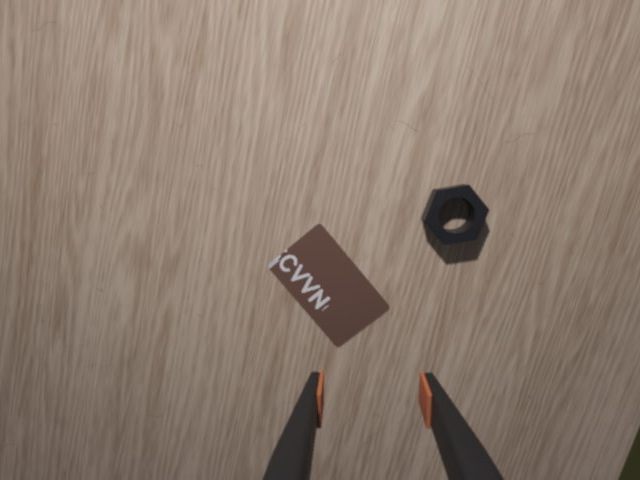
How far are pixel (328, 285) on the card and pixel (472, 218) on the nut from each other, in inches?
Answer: Around 4.6 inches
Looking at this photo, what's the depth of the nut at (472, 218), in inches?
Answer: Around 10.7 inches
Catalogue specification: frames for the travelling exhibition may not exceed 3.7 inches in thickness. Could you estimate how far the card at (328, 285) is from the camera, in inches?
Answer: Around 12.2 inches
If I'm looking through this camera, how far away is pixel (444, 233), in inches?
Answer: Around 10.7 inches
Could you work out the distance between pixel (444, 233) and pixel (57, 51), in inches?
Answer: Around 12.2 inches
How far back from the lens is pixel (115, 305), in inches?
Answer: Around 13.2 inches
